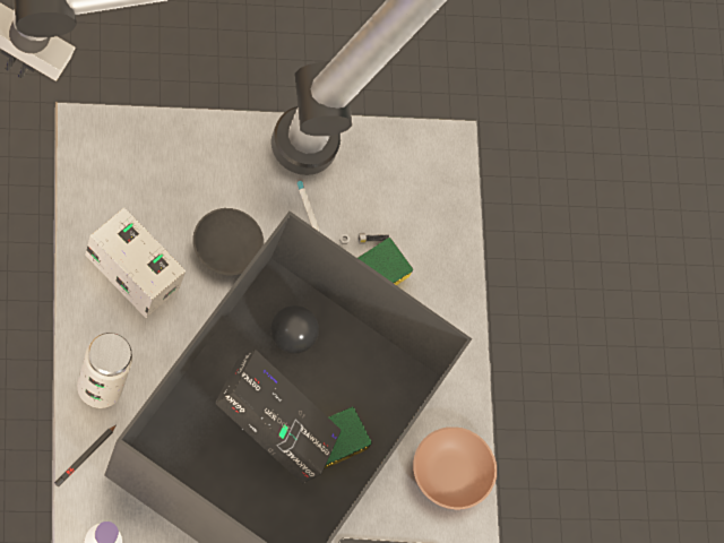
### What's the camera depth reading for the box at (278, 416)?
I'd estimate 3.3m.

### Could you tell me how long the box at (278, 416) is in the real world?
I'd say 0.2m.

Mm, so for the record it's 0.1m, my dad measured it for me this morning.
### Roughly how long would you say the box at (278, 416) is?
0.1m.

